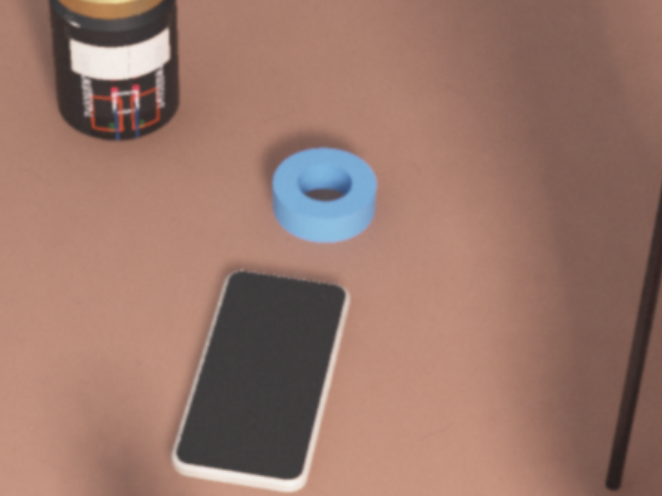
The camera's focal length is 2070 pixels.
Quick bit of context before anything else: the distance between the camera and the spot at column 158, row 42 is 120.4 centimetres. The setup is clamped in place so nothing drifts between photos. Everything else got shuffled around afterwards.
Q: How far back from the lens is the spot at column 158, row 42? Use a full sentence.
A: Relative to the camera, the spot at column 158, row 42 sits at a depth of 120.4 centimetres.
